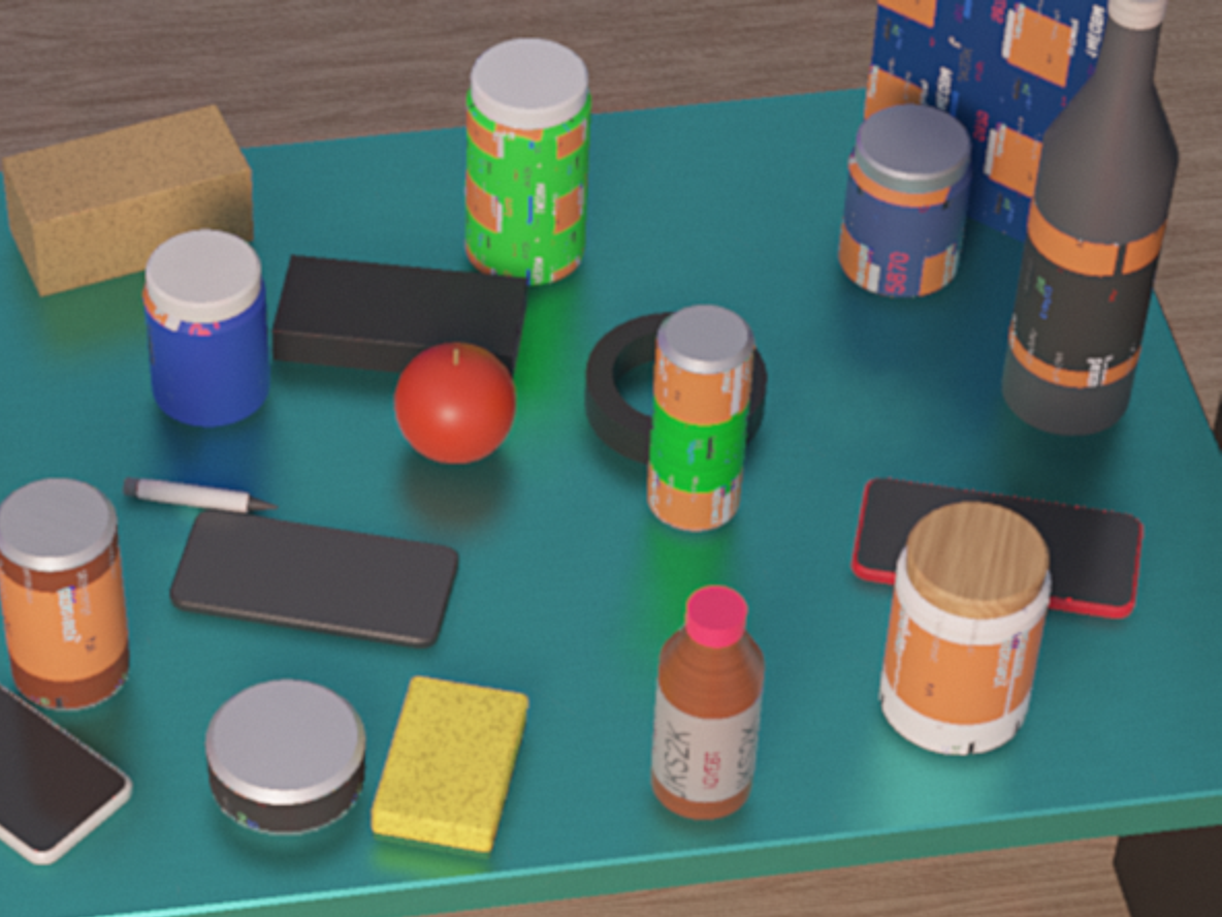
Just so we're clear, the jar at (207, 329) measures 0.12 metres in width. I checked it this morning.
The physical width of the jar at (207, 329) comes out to 0.12 metres.
